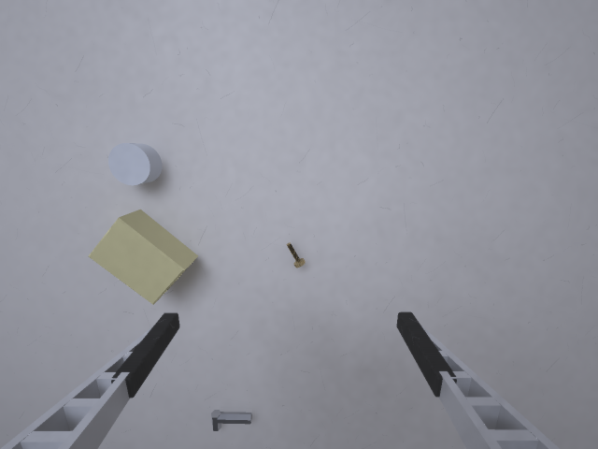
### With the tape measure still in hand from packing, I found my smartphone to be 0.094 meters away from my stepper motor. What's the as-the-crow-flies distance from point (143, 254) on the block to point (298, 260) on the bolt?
0.118 meters.

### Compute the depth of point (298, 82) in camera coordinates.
0.199 meters.

